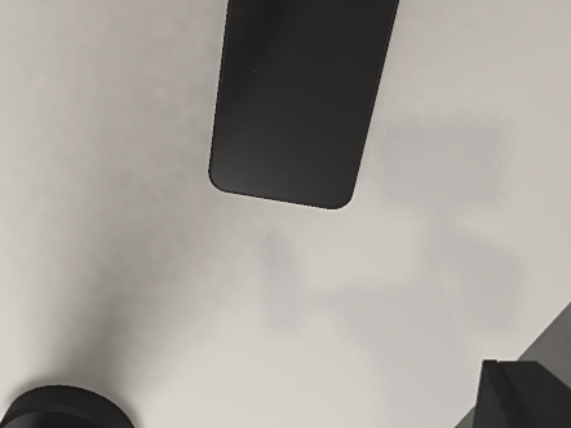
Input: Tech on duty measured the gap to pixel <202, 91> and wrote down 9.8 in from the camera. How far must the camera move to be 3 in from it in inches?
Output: 6.8 in.
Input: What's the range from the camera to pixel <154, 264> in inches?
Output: 11.3 in.
